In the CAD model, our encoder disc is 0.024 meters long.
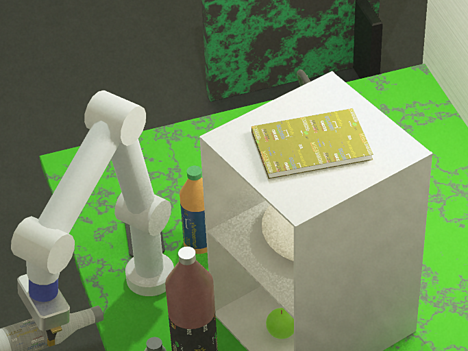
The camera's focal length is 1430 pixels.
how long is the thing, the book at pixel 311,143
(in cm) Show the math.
Distance from the camera ~ 248.4 cm
Endpoints: (259, 152), (363, 133)
Apparent size = sqrt((363 - 259)**2 + (152 - 133)**2) = 106 px
Actual size = distance from the camera * apparent size / focal length = 248.4 * 106 / 1430 = 18.4 cm
